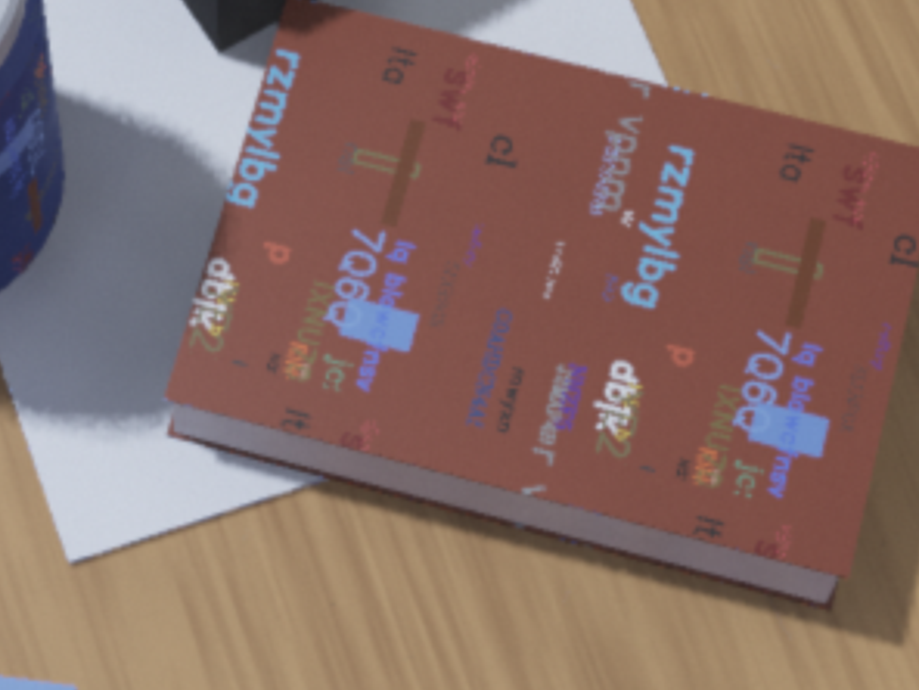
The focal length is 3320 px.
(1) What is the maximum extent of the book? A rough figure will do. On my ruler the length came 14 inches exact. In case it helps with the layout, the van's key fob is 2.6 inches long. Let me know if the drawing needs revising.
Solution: 14 inches
